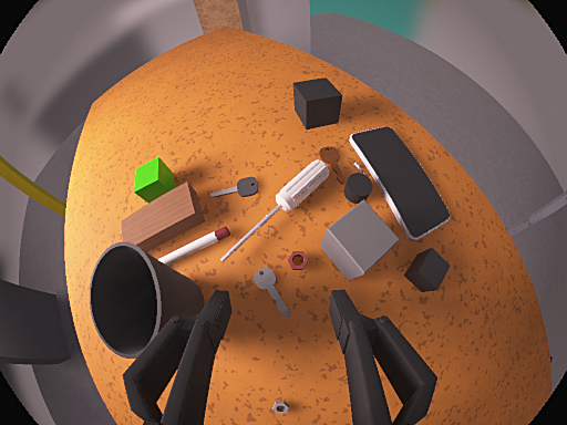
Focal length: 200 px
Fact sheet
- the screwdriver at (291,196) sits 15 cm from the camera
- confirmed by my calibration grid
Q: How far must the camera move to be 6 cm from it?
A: 9 cm
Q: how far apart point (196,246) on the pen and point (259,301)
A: 6.6 cm
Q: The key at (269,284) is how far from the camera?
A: 13.9 cm
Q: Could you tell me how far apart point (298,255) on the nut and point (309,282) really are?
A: 2.2 cm
